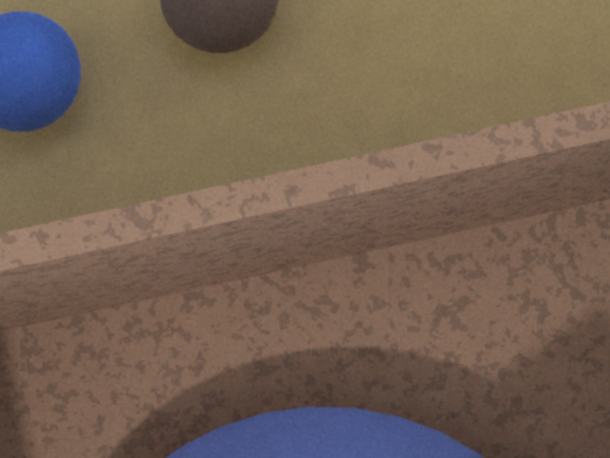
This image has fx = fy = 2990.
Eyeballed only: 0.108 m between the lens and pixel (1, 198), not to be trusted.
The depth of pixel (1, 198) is 0.997 m.
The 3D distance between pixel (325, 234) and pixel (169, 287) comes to 0.064 m.
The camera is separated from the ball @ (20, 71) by 0.965 m.
